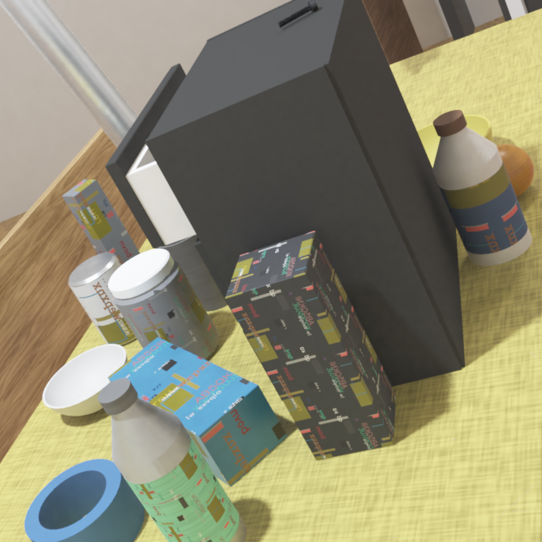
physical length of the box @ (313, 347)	20.1 cm.
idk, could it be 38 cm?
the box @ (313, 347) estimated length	20.1 cm.
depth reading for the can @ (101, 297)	116.1 cm.
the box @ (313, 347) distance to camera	73.9 cm.
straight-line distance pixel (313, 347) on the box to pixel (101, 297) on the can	46.7 cm.
